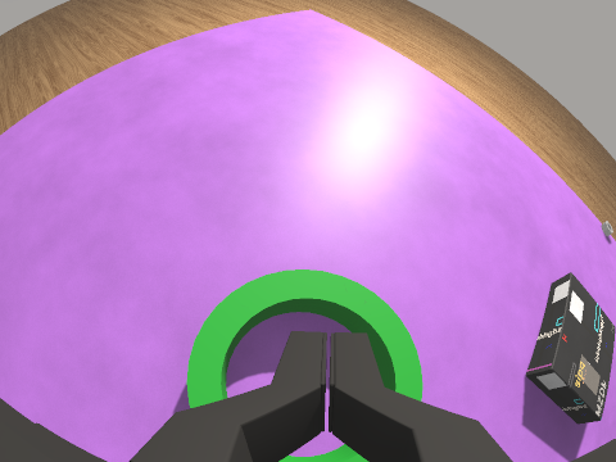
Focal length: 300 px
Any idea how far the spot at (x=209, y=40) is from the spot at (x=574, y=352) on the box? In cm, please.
46 centimetres.
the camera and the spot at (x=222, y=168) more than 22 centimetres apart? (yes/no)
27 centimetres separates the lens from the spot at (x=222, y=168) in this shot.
Yes.
